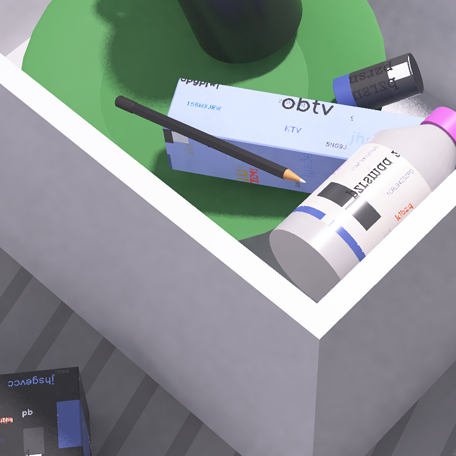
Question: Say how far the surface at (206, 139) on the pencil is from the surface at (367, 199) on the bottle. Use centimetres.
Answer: 11.7 cm

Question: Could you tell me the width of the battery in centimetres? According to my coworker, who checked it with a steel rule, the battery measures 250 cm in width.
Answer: 250 cm can't be right. It looks like about 2.6 cm.

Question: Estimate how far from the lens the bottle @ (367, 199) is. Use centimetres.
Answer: 78.1 cm

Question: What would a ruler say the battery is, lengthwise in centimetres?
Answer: 5.3 cm

